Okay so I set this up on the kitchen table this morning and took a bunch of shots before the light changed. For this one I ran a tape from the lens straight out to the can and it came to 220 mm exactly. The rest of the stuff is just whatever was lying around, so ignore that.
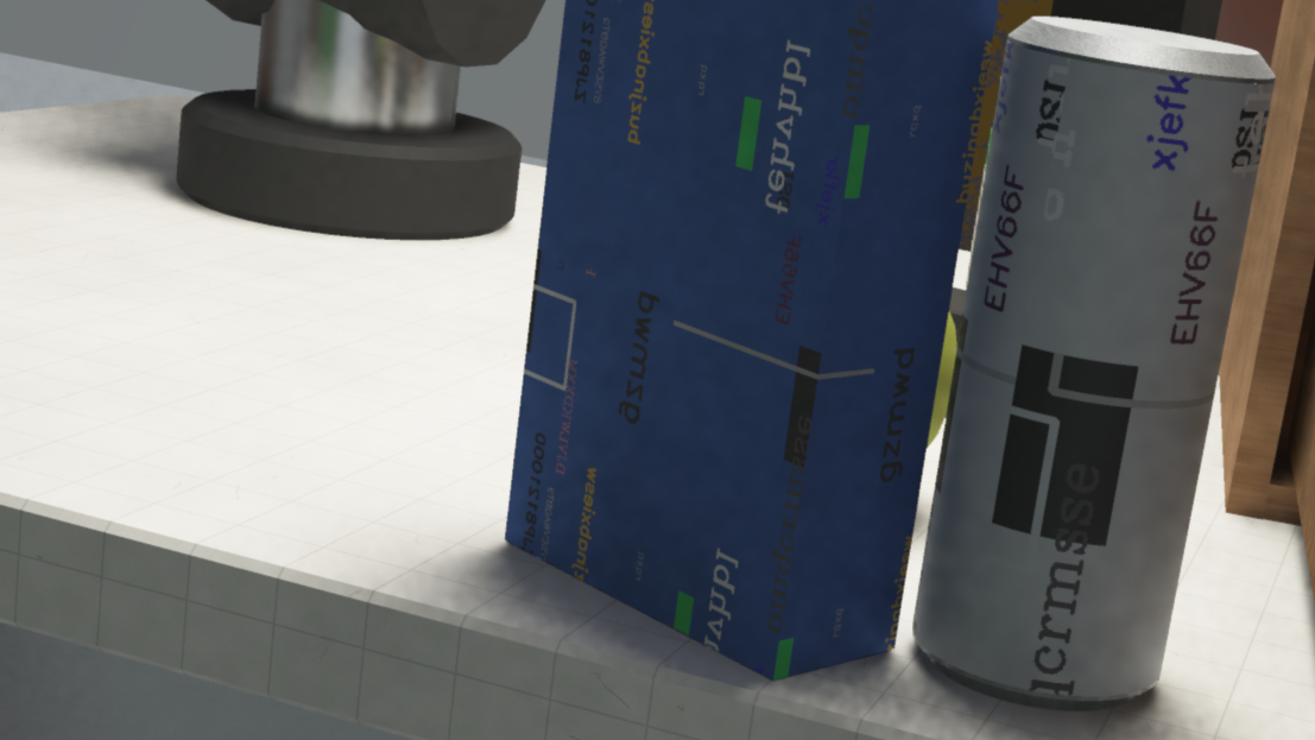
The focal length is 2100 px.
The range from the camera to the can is 220 mm.
